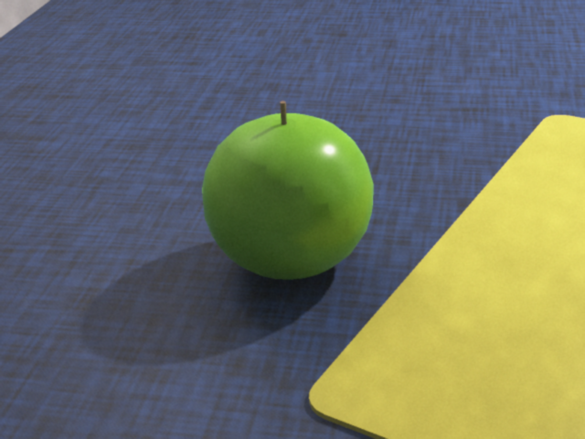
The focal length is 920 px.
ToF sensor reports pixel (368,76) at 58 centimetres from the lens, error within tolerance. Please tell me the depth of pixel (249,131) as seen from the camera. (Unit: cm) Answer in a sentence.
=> The depth is 36.8 centimeters.
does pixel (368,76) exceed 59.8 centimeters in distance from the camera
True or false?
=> False.
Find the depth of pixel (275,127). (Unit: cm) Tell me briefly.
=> 36.5 centimeters.
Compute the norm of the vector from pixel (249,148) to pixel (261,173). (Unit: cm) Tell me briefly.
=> Straight line: 1.3 centimeters.
